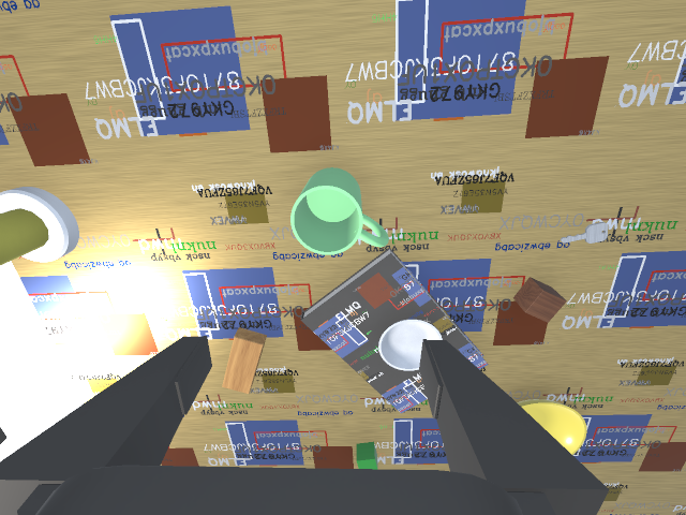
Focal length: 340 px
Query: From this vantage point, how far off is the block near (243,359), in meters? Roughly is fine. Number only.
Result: 0.46
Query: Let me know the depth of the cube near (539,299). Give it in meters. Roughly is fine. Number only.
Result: 0.4
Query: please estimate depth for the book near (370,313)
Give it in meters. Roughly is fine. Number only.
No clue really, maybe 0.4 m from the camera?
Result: 0.43
